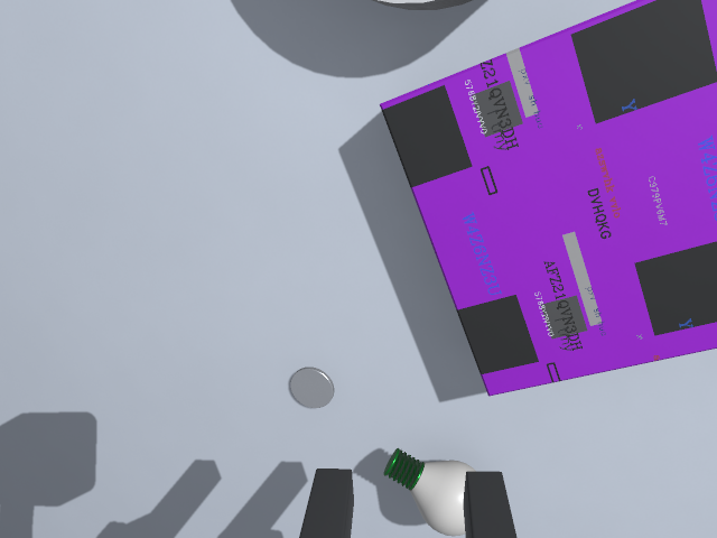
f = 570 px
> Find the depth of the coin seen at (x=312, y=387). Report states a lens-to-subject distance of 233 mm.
233 mm
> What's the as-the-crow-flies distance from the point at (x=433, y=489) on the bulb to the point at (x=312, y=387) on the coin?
62 mm
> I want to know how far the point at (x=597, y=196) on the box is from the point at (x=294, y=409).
150 mm
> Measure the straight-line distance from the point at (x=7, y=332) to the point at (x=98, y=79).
132 mm
